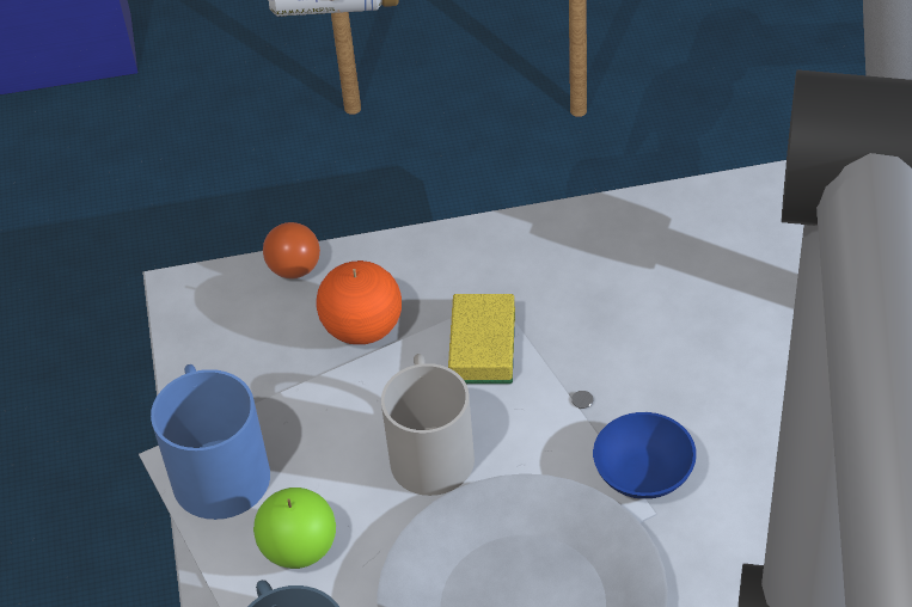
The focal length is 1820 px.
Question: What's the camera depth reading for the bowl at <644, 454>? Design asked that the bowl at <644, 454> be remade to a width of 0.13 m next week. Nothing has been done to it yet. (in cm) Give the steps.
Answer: Actual size ≈ 8.6 cm
Endpoints: (611, 487), (677, 422)
Apparent size = √((677 − 611)² + (487 − 422)²) = 93 px
Distance from the camera = focal length × actual size ÷ apparent size = 1820 × 8.6 ÷ 93 = 168.3 cm
